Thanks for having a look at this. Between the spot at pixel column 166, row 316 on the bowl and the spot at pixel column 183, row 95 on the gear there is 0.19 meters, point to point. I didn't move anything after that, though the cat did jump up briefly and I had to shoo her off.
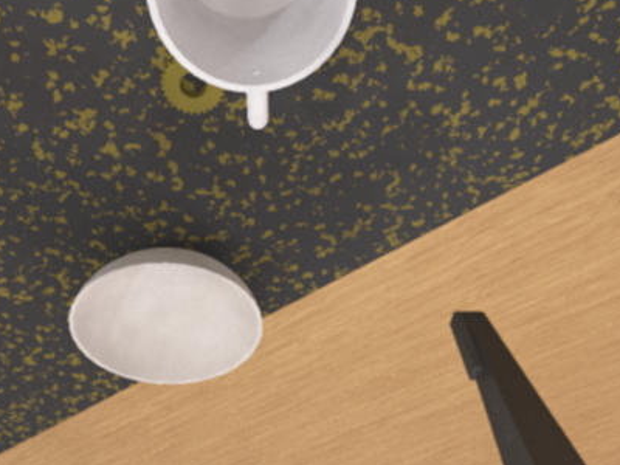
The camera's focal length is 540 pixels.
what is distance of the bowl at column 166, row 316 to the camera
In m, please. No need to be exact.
roughly 0.41 meters
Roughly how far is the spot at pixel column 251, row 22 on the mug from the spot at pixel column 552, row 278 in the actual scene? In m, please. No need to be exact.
roughly 1.6 meters
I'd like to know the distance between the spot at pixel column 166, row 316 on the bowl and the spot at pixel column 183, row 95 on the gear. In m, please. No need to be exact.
0.19 meters
